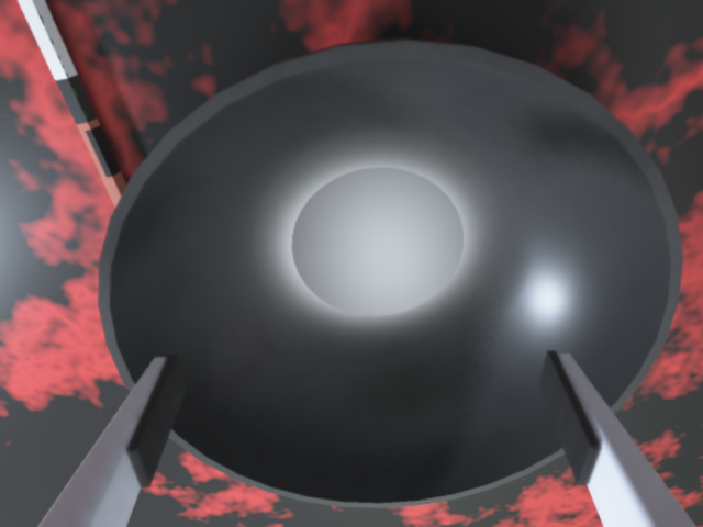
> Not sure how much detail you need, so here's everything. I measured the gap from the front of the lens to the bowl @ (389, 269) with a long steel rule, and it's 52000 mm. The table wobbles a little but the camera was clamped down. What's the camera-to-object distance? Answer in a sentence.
52000 mm can't be right. It looks like about 196 mm.
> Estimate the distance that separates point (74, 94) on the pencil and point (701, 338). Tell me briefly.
257 mm or so.
